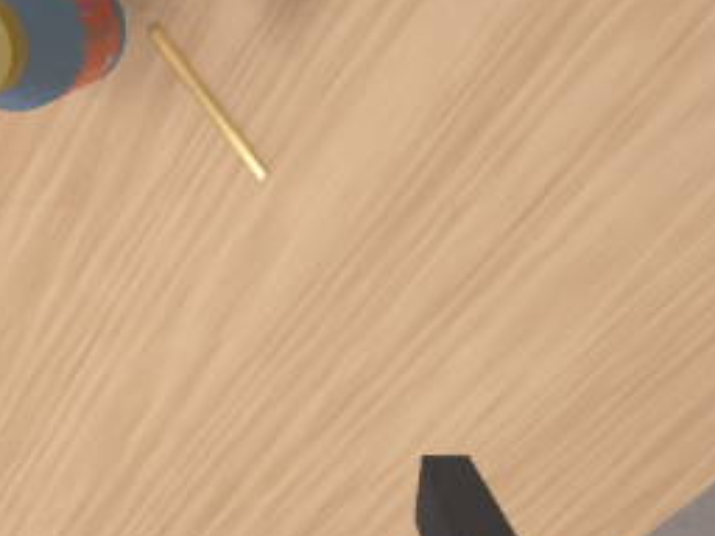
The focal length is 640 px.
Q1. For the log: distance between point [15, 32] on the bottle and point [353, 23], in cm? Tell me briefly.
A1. ~15.3 cm

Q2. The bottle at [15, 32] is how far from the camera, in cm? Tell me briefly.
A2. 17.5 cm.

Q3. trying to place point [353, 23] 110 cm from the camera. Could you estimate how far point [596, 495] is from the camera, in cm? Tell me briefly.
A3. Maybe 40.9 cm.

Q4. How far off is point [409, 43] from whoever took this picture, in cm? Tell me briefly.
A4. 29.5 cm from the camera.

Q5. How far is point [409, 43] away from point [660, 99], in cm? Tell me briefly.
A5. Around 11.7 cm, point to point.

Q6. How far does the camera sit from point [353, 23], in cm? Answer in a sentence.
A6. It's about 28.9 cm away.

